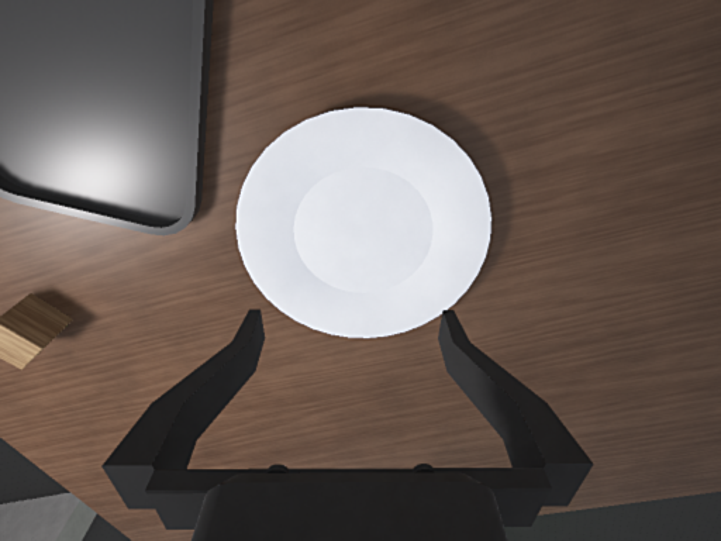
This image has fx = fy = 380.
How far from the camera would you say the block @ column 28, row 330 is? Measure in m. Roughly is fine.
0.35m
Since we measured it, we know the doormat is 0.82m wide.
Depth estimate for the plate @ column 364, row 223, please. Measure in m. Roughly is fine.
0.32m
